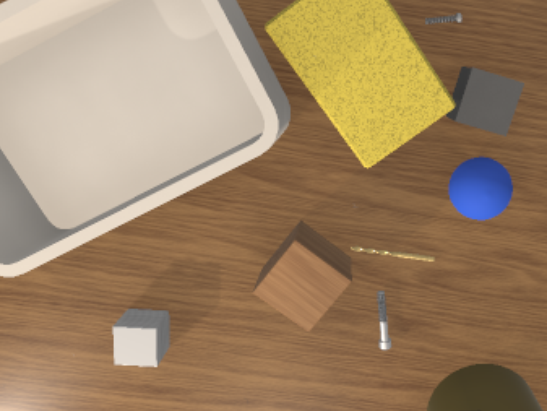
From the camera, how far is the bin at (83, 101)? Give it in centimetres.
40.2cm from the camera.
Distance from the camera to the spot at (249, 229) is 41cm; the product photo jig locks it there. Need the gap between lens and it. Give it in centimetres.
Depth: 41cm.
